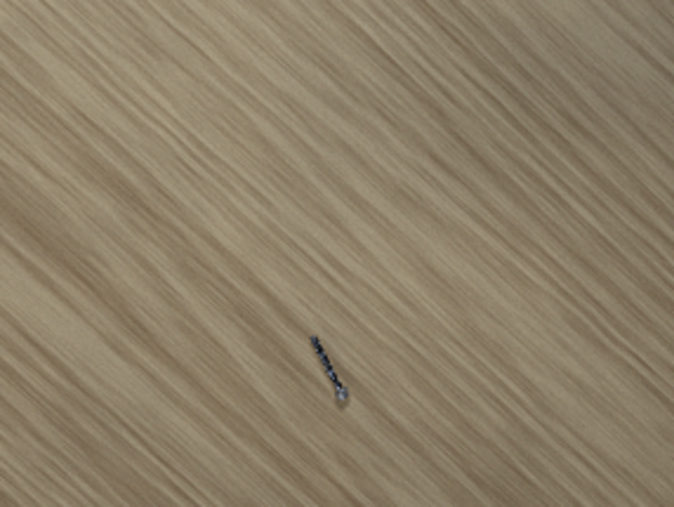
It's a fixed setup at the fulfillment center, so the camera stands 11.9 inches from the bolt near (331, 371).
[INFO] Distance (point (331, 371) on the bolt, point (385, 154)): 3.4 inches
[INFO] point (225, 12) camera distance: 10.9 inches
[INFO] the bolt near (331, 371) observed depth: 11.9 inches
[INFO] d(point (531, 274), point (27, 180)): 7.7 inches
